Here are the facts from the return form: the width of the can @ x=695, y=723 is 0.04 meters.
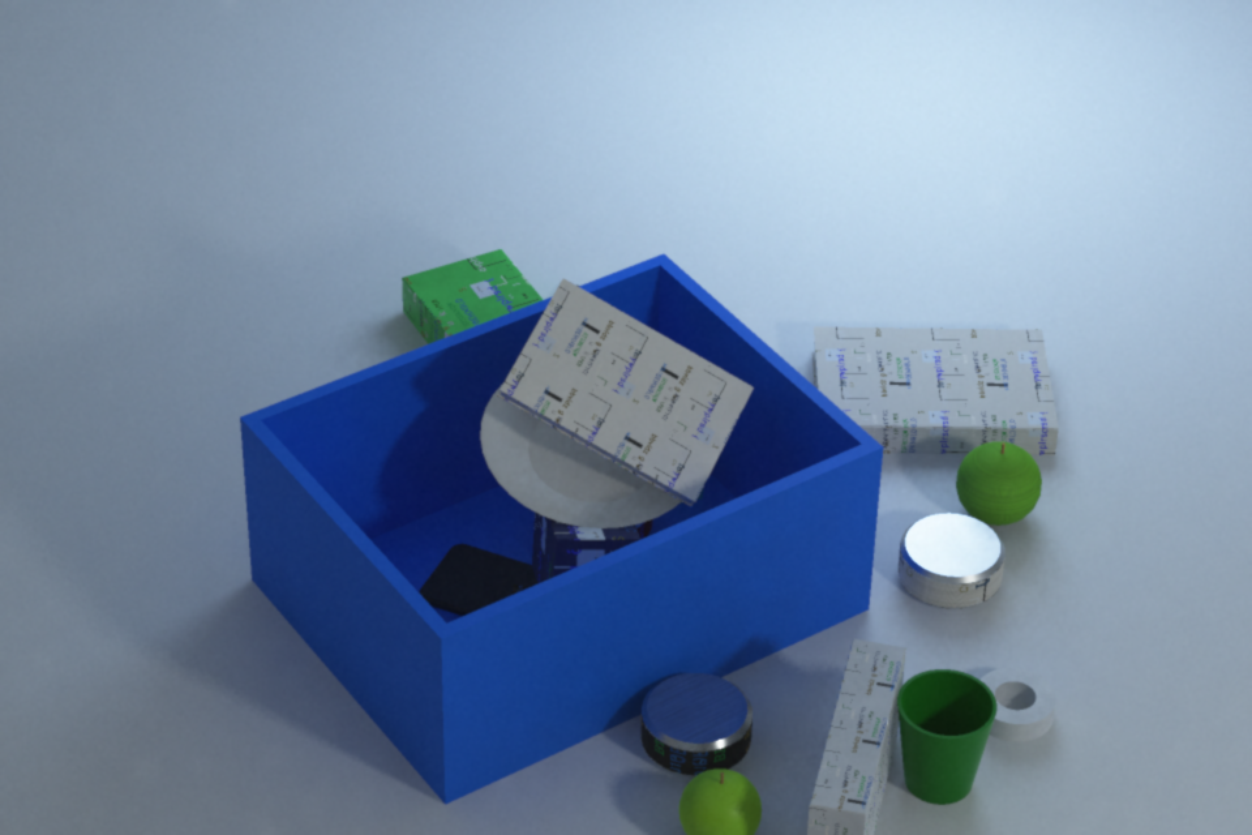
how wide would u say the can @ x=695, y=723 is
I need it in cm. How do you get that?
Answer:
Actual span = 4.0 cm (your figure)
There's nothing to calculate: the width is 4.0 cm.
